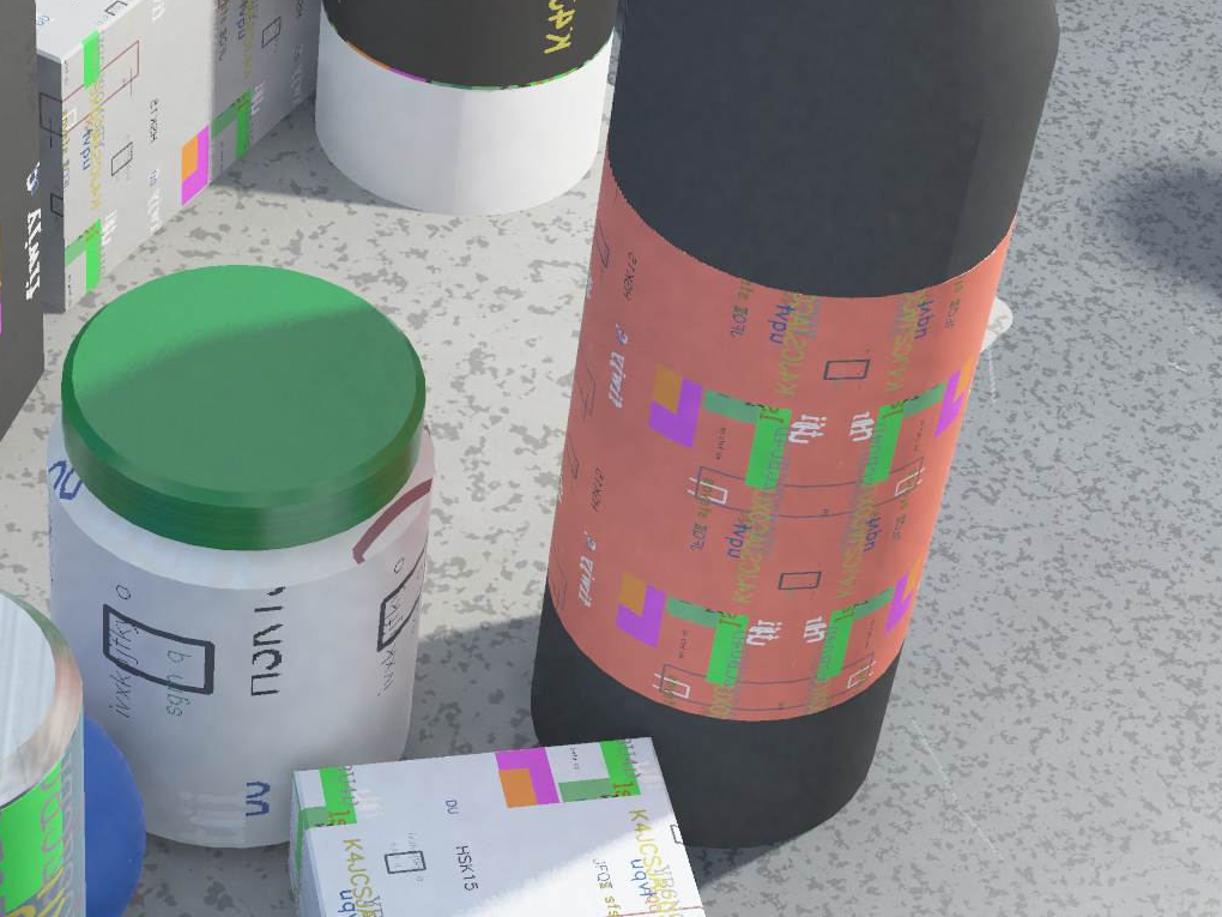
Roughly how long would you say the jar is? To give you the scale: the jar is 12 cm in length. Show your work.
True size ≈ 12.0 cm (your figure)
There's nothing to calculate: the length is 12.0 cm.
